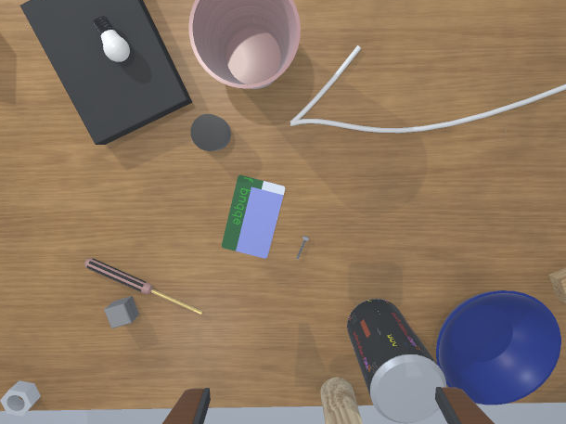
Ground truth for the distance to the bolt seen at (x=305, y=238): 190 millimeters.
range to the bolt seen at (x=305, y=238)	190 millimeters
